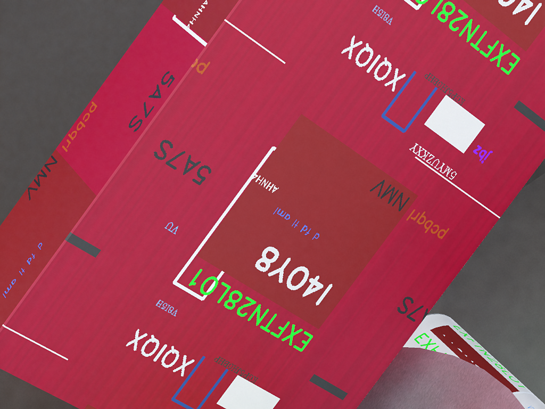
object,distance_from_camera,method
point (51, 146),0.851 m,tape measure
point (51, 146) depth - 0.851 m
